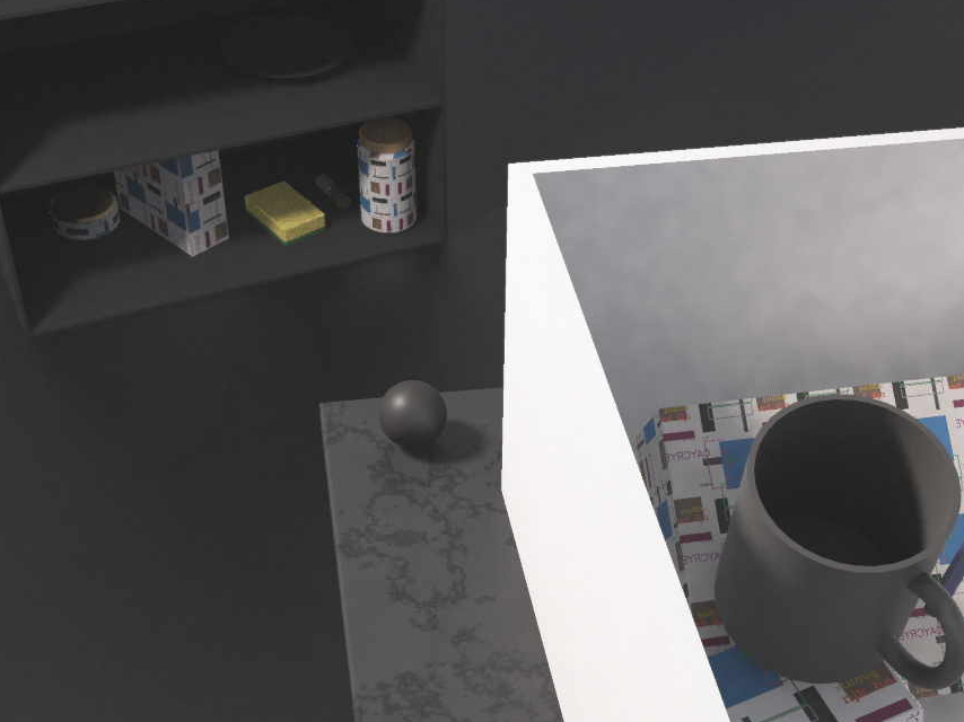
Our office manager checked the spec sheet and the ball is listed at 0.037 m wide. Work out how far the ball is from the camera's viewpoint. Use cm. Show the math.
Real span ≈ 3.7 cm (given)
Endpoints: (378, 414), (446, 414)
Apparent span = 446 − 378 = 68 px
Focal length ≈ 1620 px
Distance from the camera = focal length × real span ÷ apparent span = 1620 × 3.7 ÷ 68 = 88.1 cm
